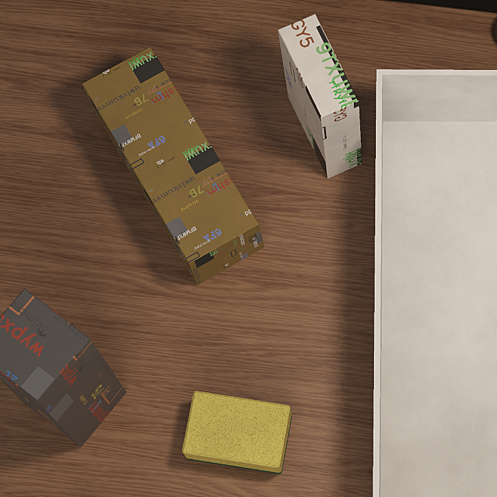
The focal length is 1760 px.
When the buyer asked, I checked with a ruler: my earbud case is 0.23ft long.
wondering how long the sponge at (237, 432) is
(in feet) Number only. 0.3
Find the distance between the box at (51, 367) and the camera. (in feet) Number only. 4.7
